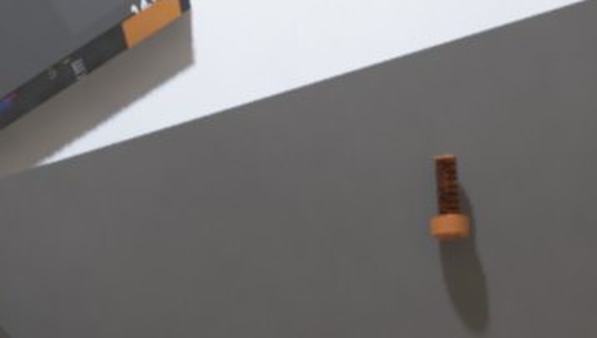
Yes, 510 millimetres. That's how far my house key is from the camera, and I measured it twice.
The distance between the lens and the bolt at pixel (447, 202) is 1121 millimetres.
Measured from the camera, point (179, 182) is 1132 millimetres away.
